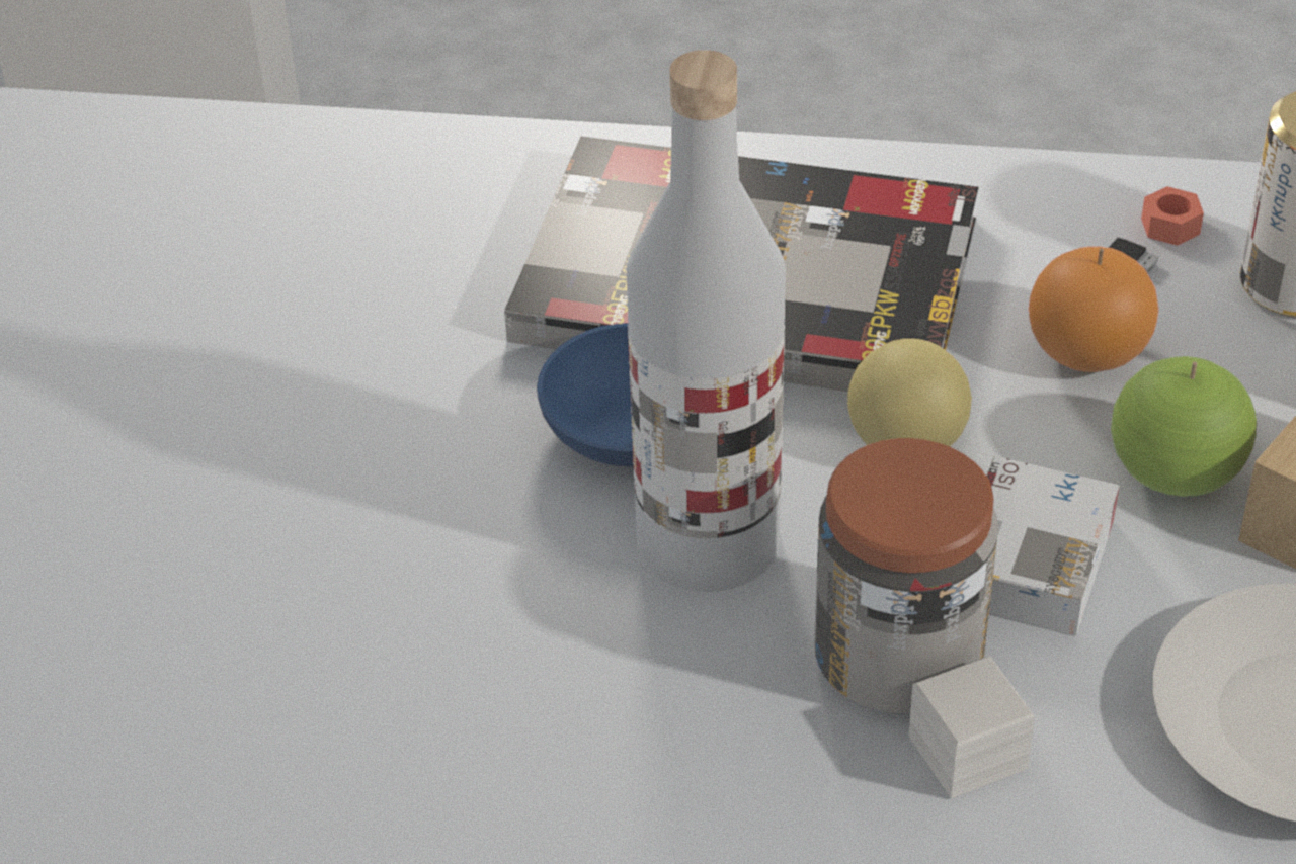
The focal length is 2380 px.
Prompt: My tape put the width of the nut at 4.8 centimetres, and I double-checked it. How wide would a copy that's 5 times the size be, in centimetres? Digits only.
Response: 24

